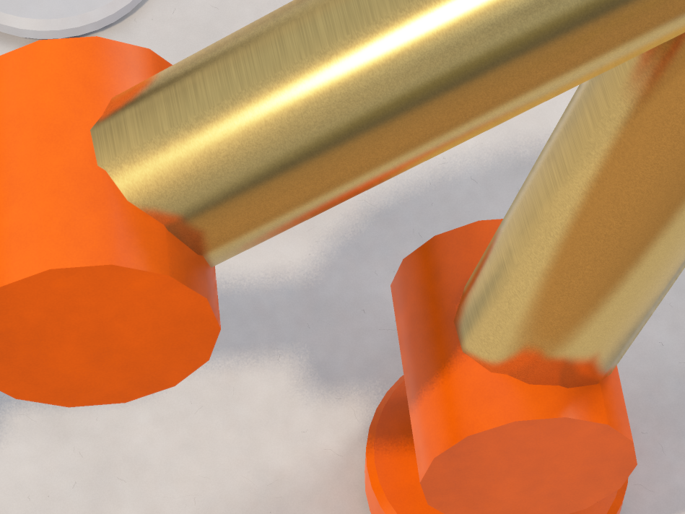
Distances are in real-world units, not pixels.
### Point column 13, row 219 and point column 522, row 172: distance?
514 millimetres

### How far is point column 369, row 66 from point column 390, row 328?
438 millimetres

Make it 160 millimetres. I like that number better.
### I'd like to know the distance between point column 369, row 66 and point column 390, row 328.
438 millimetres

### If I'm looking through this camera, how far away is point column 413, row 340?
1103 millimetres

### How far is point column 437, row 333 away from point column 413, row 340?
18 millimetres

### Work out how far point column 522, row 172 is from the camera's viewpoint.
1334 millimetres

